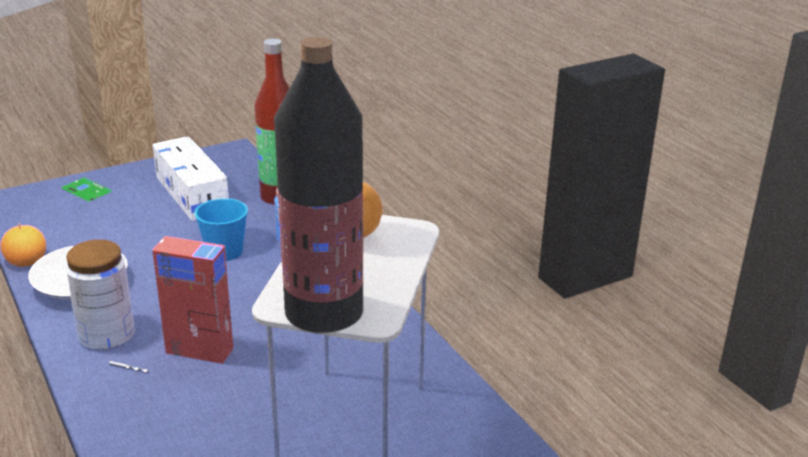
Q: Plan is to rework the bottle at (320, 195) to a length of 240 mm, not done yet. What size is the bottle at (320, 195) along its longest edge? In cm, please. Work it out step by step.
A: Depth ≈ 101.3 cm
Edges: (318, 37), (319, 332)
Span in pixels = sqrt((319 - 318)^2 + (332 - 37)^2) = 295 px
Focal length ≈ 1000 px
Actual span = depth * span in pixels / focal length = 101.3 * 295 / 1000 = 29.9 cm
